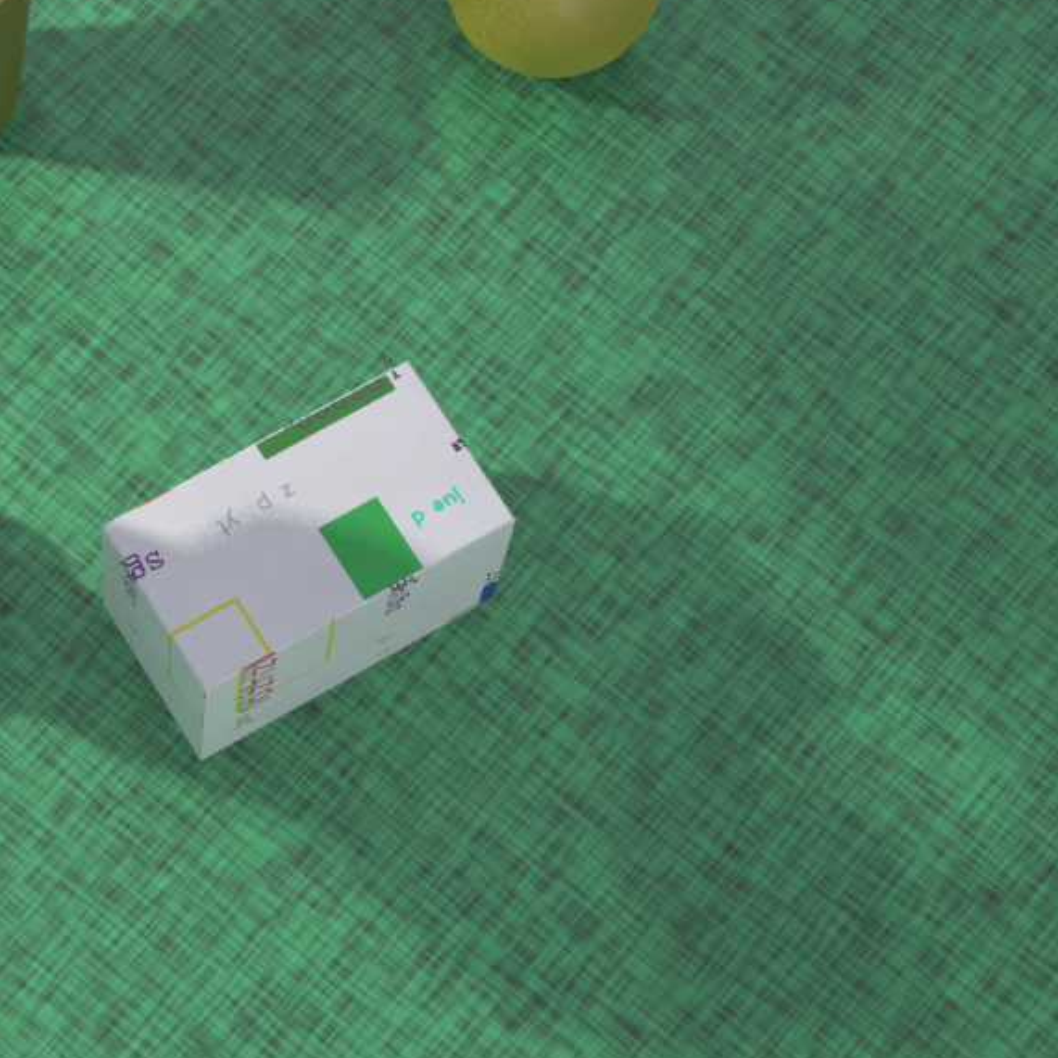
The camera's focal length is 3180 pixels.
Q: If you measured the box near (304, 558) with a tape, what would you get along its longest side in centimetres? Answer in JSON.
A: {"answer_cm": 13.4}
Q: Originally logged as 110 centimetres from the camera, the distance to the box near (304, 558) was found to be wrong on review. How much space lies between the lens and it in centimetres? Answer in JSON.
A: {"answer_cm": 105.7}
